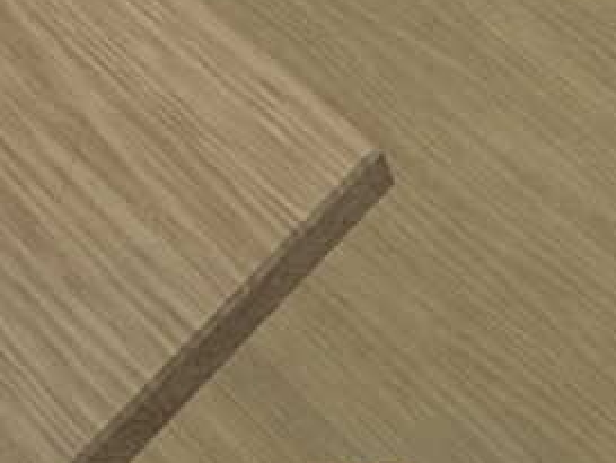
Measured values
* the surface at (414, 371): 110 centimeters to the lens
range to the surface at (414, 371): 110 centimeters
